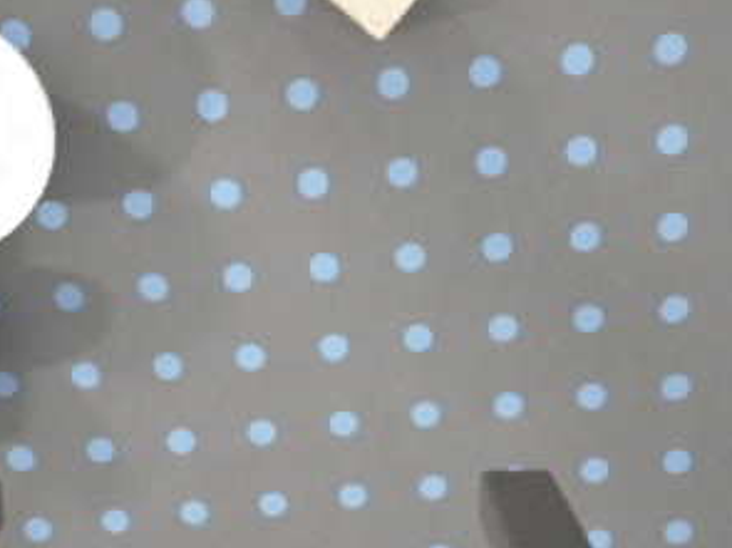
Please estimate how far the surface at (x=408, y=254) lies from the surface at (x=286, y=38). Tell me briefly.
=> They're about 4.3in apart.
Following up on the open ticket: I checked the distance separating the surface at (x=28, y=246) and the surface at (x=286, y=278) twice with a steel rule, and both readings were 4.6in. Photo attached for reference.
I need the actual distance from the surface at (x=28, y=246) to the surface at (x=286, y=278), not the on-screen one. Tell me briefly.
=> Based on your figure, 4.6in.
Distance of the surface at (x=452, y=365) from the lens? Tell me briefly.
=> 14.5in.
